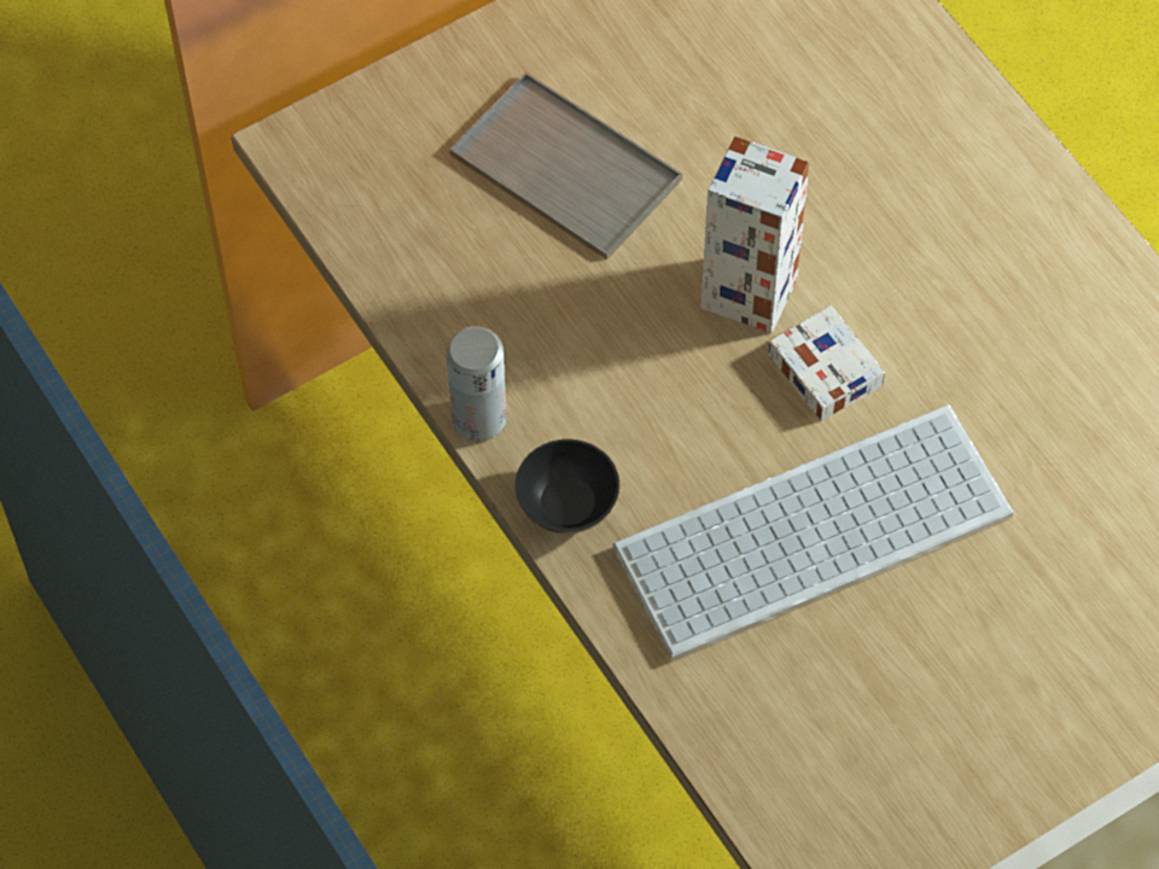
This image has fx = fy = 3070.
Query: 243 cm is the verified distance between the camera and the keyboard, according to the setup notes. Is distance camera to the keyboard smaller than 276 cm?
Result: Yep.
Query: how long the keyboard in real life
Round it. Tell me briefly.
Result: 30 cm end to end.
